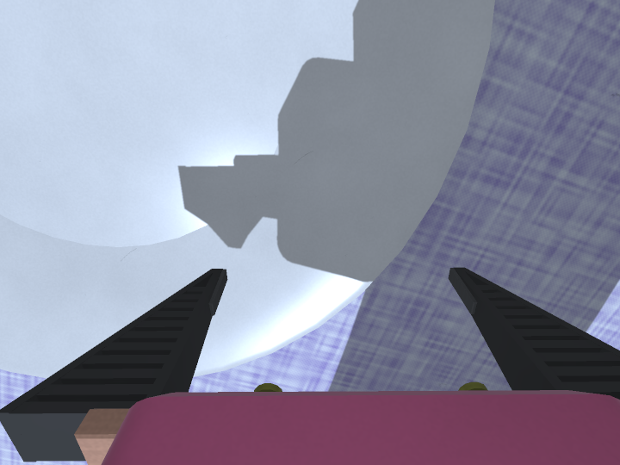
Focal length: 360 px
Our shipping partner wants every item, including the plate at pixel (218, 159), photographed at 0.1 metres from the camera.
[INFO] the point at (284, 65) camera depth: 0.12 metres.
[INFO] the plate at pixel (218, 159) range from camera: 0.13 metres.
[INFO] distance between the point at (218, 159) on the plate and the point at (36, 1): 0.07 metres.
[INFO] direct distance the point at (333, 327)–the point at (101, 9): 0.15 metres.
